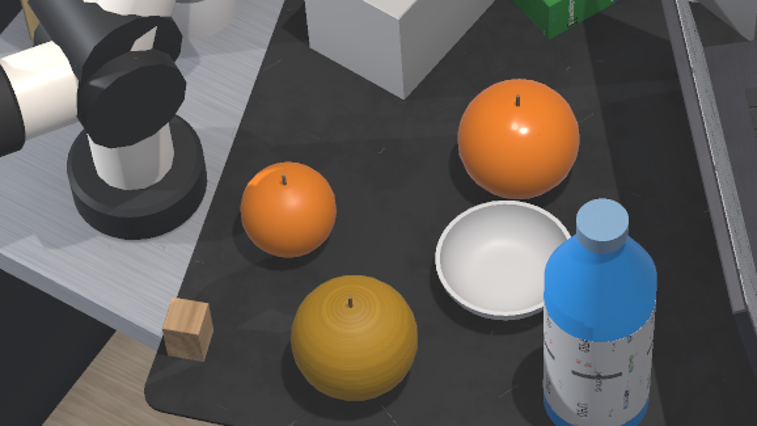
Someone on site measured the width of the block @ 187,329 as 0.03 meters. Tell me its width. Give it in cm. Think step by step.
Actual size: about 3.0 cm (from the question)
Answer: 3.0 cm
